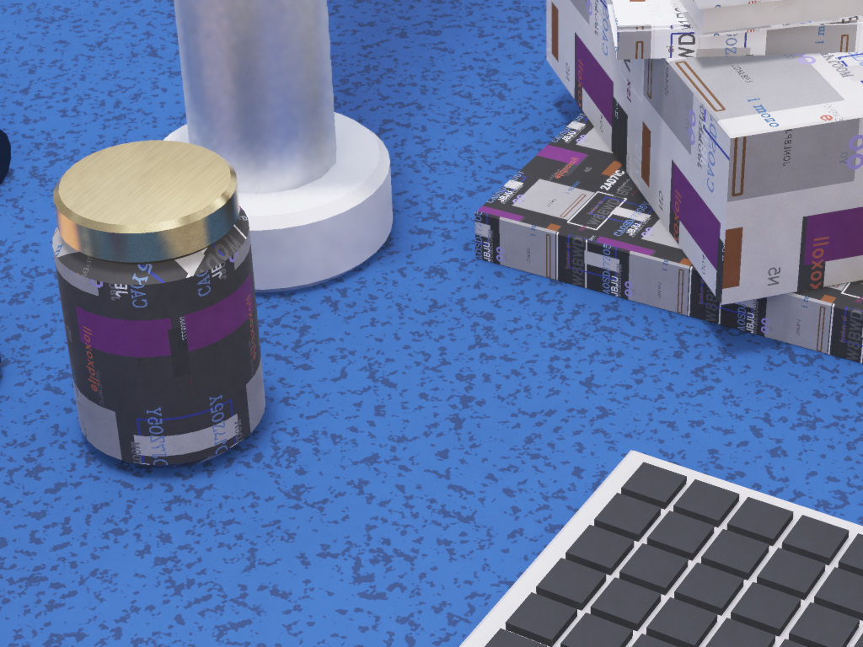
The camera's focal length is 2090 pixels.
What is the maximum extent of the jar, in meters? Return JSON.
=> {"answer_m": 0.113}
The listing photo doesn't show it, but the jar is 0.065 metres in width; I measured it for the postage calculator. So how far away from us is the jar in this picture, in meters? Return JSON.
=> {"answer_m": 0.686}
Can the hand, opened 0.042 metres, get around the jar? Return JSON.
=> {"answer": false}
